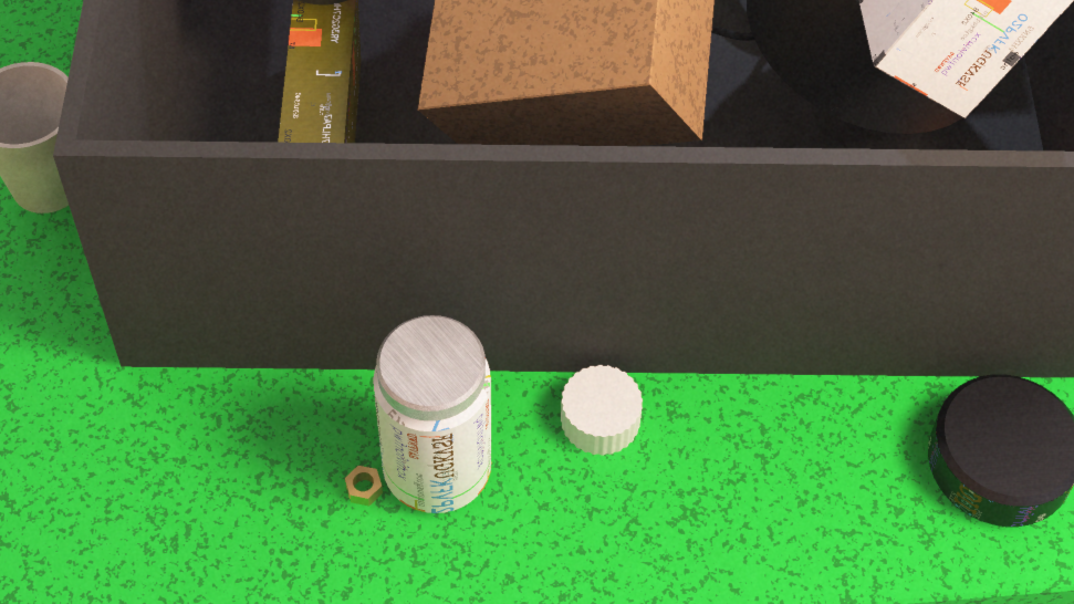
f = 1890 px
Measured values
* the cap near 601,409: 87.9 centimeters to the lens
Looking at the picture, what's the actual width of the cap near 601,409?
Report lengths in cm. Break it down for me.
Distance: about 87.9 cm, as given
Endpoints: (561, 406), (640, 413)
Apparent span = sqrt((640 - 561)^2 + (413 - 406)^2) = 79 px
True span = distance * apparent span / focal length = 87.9 * 79 / 1890 = 3.7 cm
